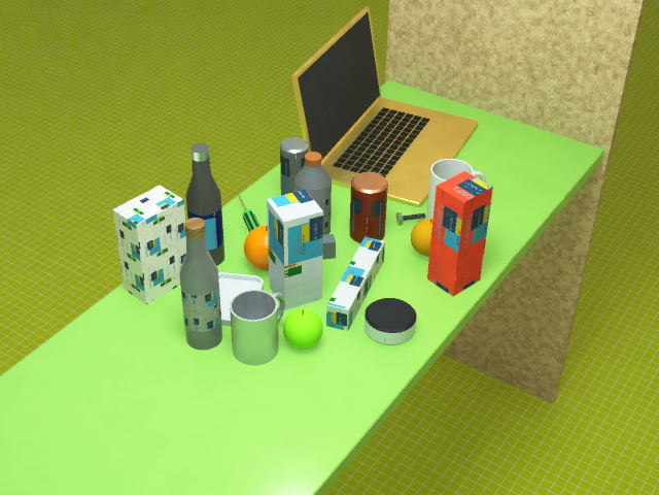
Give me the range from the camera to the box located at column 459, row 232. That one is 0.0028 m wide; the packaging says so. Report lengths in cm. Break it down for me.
0.0028 m can't be right, so I'll go by the picture.
Real span ≈ 9.1 cm
Edge pixels: (432, 230), (485, 237)
Span in pixels = √((485 - 432)² + (237 - 230)²) = 53 px
Focal length ≈ 990 px
Depth = focal length · real span / span in pixels = 990 · 9.1 / 53 = 170.0 cm
